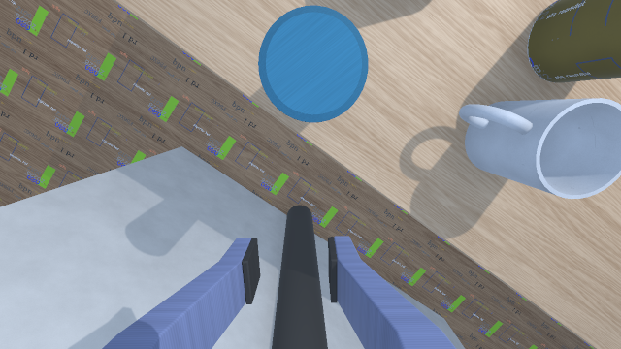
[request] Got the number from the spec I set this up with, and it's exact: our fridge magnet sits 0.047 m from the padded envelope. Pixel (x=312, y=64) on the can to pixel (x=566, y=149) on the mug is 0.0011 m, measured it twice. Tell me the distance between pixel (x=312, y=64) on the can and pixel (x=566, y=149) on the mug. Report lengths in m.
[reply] It looks closer to 0.252 m, so I'd double-check that 0.0011 m.
